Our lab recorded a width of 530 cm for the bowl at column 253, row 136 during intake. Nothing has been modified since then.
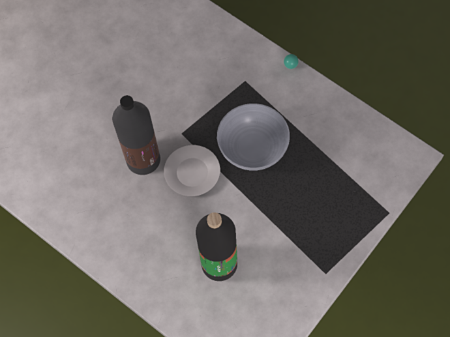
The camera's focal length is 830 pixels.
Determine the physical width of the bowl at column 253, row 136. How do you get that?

530 cm can't be right, so I'll go by the picture.
Depth: about 210.8 cm
Endpoints: (217, 137), (289, 137)
Size in the image = 289 - 217 = 72 px
Physical size = depth * size in the image / focal length = 210.8 * 72 / 830 = 18.3 cm
